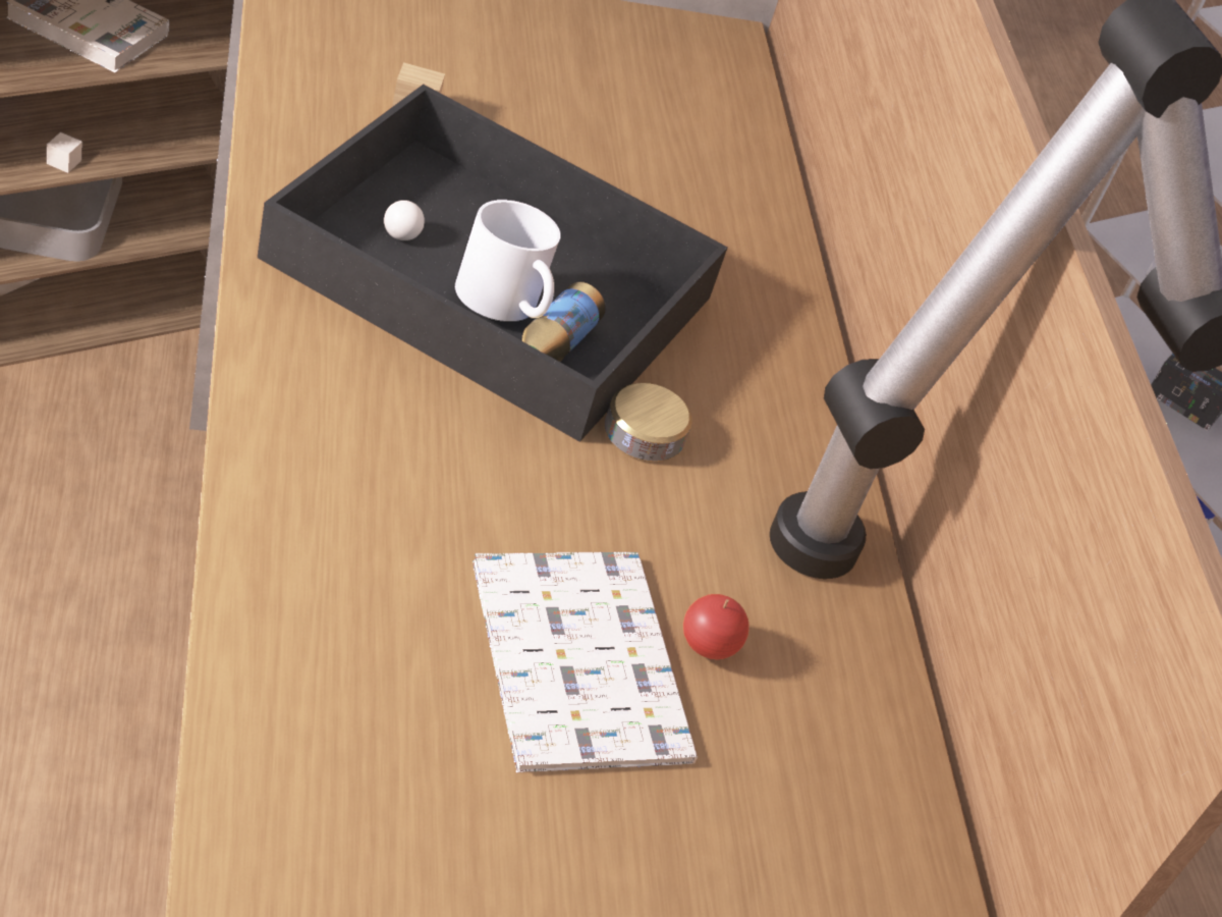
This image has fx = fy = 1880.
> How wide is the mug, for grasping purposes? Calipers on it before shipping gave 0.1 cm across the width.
Roughly 0.1 m. The 0.1 cm figure must have the wrong number or unit.
